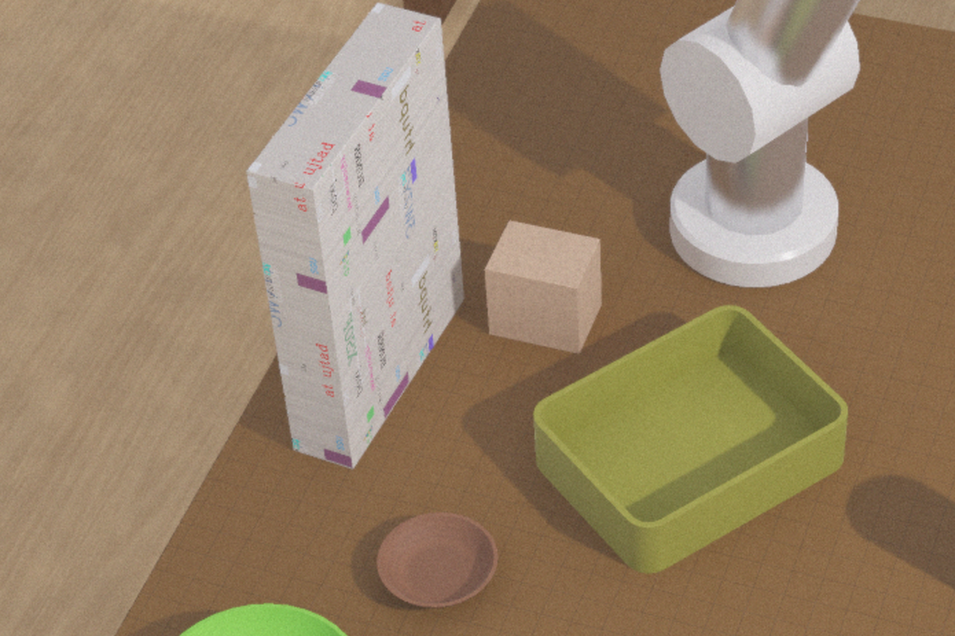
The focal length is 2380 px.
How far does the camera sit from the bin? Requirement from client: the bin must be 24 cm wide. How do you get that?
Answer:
Physical size ≈ 21.3 cm
Opposite edges: (571, 502), (808, 367)
Size in the image = sqrt((808 - 571)^2 + (502 - 367)^2) = 273 px
Distance = focal length * physical size / size in the image = 2380 * 21.3 / 273 = 185.7 cm
